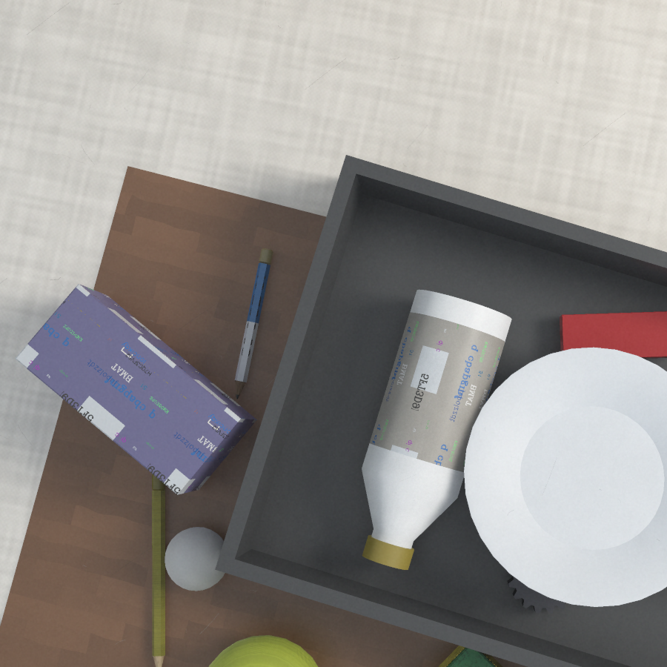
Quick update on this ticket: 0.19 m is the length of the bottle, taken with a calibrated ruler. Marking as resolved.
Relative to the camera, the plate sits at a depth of 0.949 m.
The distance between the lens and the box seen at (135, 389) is 0.926 m.
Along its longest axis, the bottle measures 0.19 m.
